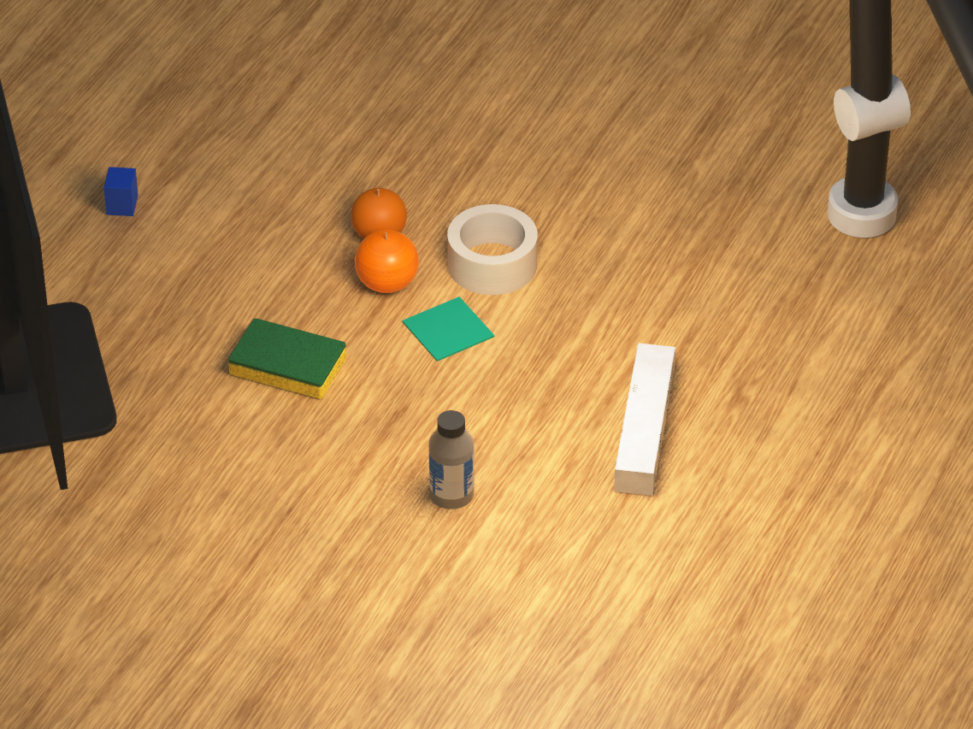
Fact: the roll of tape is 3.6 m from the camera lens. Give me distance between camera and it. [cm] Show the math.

Distance from the camera ≈ 360.0 cm (given)
No estimate is needed, so the answer is 360.0 cm.
